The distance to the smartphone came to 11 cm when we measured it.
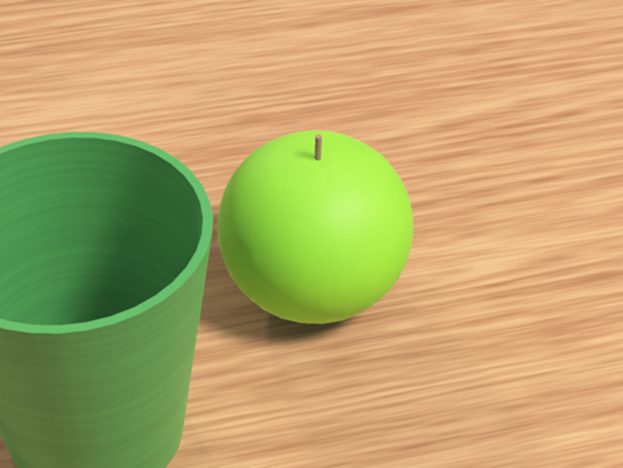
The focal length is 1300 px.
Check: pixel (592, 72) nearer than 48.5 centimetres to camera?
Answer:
no
